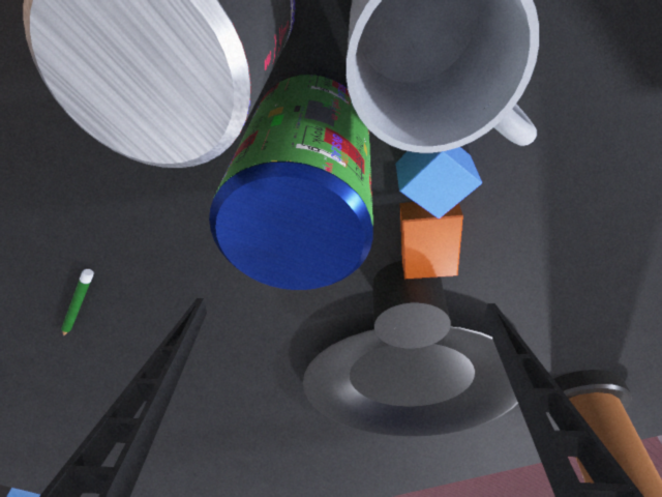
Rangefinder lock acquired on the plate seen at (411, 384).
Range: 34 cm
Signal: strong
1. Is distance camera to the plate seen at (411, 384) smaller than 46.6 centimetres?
Yep
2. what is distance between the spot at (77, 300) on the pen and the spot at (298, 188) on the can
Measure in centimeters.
24.7 centimetres
